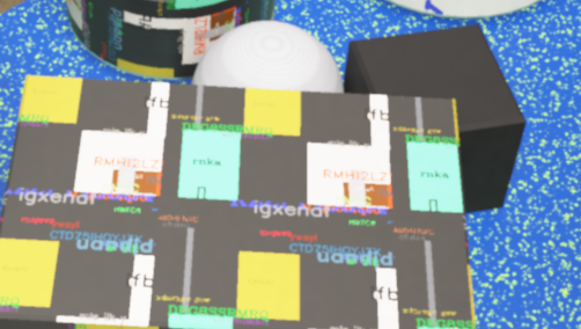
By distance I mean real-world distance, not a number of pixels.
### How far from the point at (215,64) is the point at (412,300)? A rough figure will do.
11 cm.

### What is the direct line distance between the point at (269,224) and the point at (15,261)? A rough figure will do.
6 cm.

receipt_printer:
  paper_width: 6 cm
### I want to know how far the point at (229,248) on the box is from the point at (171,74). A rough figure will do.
12 cm.

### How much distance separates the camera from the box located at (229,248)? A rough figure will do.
34 cm.

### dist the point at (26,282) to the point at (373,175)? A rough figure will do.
9 cm.

